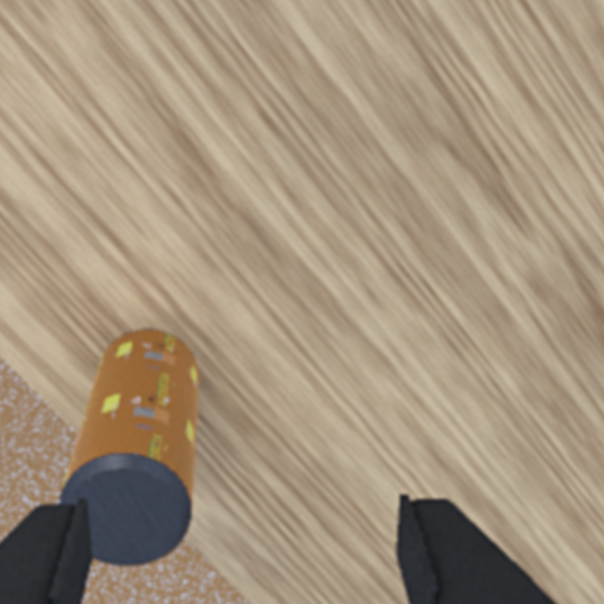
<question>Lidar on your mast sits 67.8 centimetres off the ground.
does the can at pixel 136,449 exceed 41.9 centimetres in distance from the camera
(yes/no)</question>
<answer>no</answer>
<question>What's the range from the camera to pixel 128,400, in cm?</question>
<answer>around 38.5 centimetres</answer>
